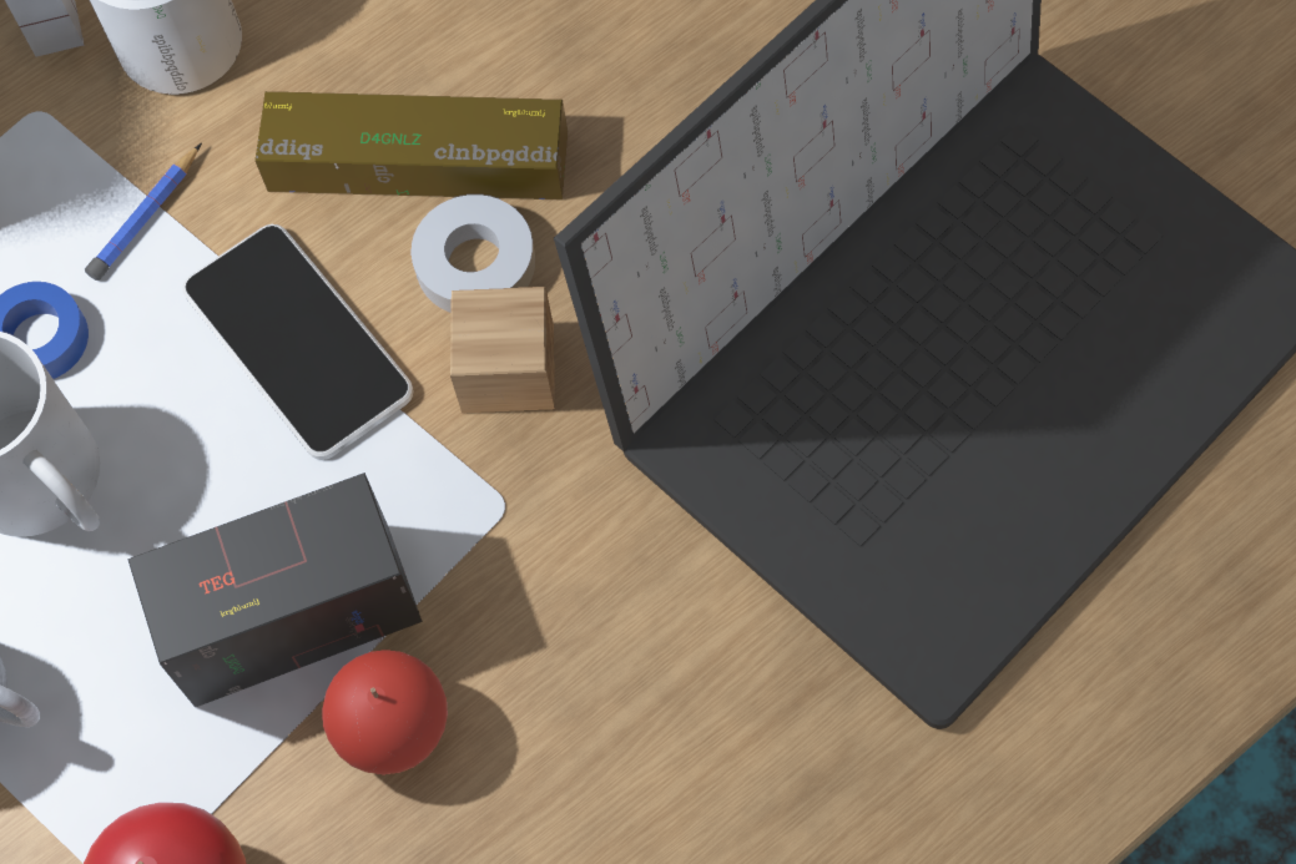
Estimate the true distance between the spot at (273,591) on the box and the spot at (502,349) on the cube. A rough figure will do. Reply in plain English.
The segment joining the spot at (273,591) on the box and the spot at (502,349) on the cube has a length of 19 centimetres.

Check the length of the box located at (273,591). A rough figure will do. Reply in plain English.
The longest visible dimension of the box located at (273,591) is 13 centimetres.

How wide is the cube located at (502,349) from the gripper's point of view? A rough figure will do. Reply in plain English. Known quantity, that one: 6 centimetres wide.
Width-wise, the cube located at (502,349) comes in at 6 centimetres.

